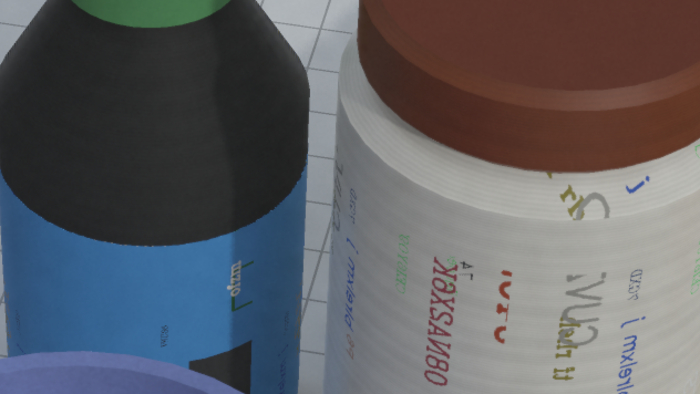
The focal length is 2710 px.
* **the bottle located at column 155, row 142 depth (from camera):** 44.3 cm
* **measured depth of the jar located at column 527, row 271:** 39.5 cm
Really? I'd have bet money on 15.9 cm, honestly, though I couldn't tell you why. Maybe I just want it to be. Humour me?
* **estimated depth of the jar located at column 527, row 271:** 39.5 cm
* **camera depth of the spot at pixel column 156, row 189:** 44.4 cm
